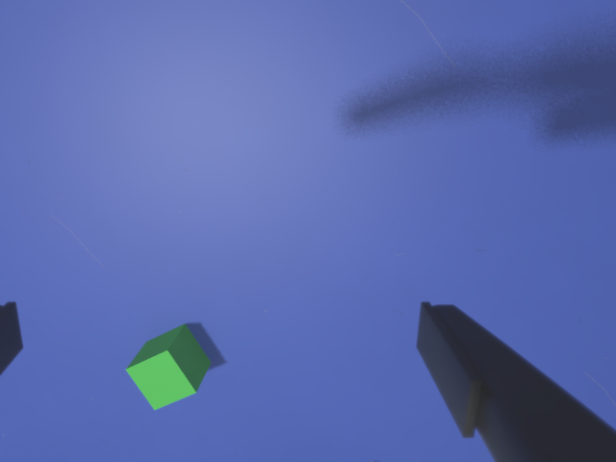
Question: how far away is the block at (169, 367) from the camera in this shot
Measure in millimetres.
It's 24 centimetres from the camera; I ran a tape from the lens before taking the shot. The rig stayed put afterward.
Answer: 240

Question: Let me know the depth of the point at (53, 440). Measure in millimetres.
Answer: 296

